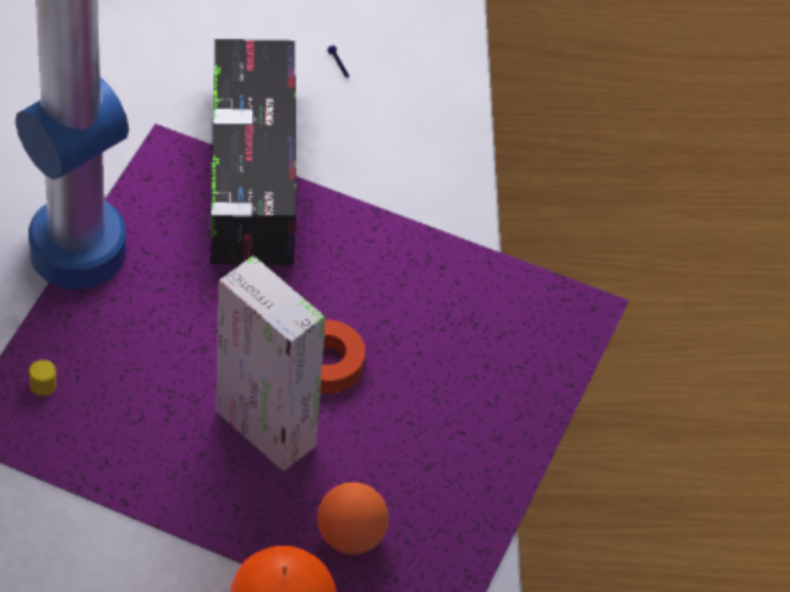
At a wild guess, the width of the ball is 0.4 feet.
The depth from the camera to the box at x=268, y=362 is 6.8 feet.
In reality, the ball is 0.2 feet wide.
